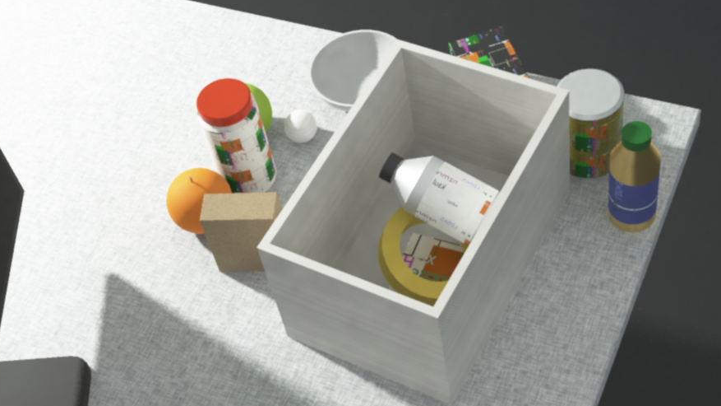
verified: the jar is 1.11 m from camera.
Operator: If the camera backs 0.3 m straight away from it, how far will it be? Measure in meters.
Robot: 1.41 m.
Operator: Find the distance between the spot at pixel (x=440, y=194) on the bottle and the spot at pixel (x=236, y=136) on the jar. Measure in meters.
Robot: Roughly 0.2 m.
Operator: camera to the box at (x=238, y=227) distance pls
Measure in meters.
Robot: Roughly 1.08 m.
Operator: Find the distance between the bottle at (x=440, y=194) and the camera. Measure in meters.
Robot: Roughly 1.01 m.
